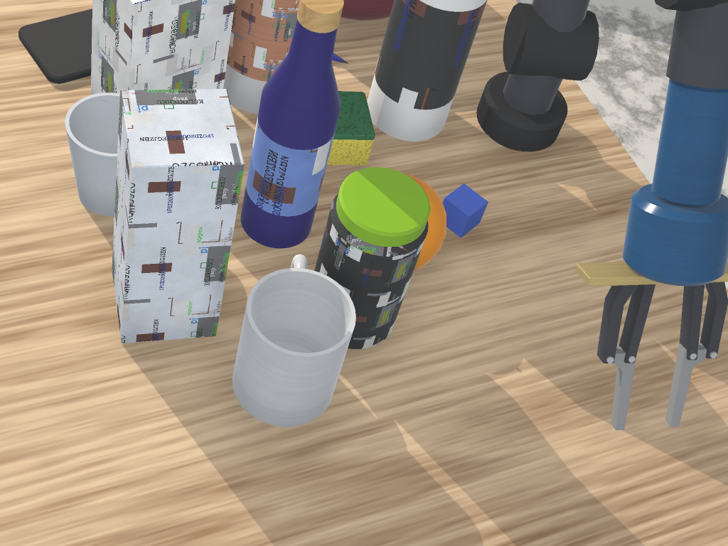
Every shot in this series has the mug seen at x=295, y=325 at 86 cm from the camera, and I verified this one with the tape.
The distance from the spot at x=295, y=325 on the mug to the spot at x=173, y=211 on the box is 15 cm.
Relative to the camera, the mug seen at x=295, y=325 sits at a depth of 86 cm.
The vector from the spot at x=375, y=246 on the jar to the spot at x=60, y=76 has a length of 38 cm.
